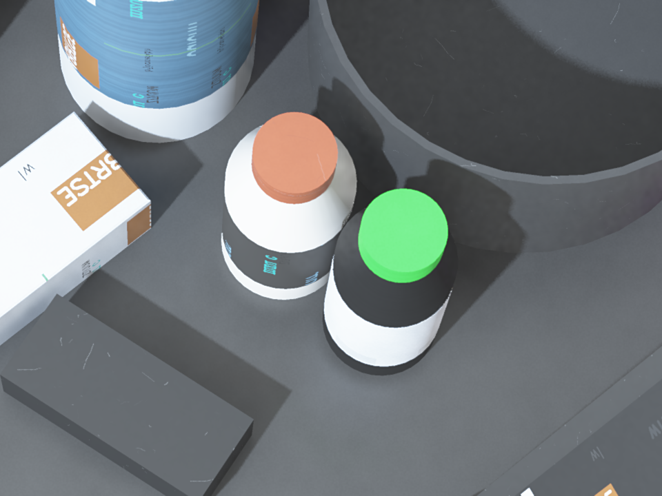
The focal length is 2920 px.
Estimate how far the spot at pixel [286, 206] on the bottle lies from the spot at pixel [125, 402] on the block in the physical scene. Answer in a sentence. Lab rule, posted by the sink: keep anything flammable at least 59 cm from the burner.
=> The straight-line distance between the spot at pixel [125, 402] on the block and the spot at pixel [286, 206] on the bottle is 10.3 cm.
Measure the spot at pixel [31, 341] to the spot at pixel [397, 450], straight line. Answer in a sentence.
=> Measured in 3D, the distance from the spot at pixel [31, 341] to the spot at pixel [397, 450] is 14.4 cm.
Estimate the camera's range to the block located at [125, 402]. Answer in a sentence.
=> The camera is separated from the block located at [125, 402] by 107.7 cm.
